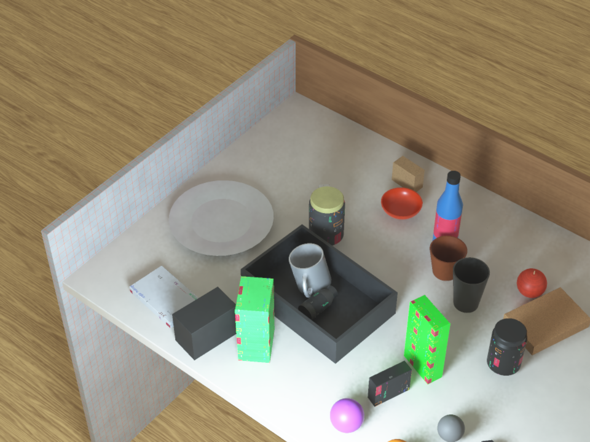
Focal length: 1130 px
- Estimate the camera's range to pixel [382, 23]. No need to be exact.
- Depth: 469 cm.
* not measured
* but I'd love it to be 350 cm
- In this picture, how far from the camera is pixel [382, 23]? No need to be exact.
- I'd say 469 cm.
